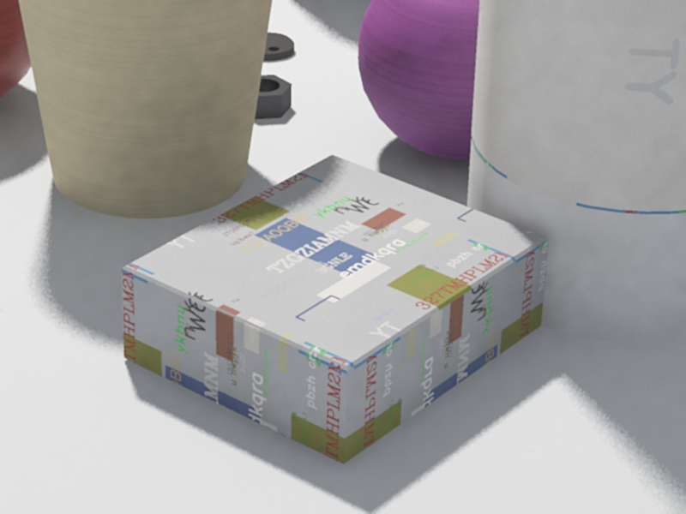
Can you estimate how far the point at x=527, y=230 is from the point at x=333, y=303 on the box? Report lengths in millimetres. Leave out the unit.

67

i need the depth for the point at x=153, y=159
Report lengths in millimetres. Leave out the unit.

628

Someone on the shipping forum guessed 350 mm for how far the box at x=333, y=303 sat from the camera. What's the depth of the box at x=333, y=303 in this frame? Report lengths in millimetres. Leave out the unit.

544

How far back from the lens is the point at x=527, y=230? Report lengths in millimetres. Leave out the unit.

580

